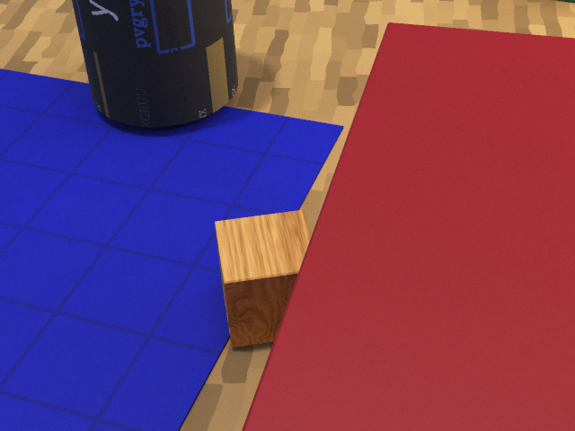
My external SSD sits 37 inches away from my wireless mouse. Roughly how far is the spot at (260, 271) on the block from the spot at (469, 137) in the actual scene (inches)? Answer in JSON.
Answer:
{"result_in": 3.6}
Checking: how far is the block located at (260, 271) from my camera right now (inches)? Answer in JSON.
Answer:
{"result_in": 12.5}
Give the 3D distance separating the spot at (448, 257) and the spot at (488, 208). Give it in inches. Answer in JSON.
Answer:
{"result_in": 0.9}
